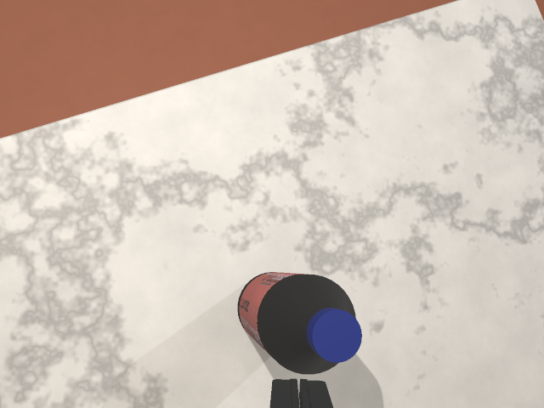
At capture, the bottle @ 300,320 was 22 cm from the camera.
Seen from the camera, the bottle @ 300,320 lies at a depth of 22 cm.
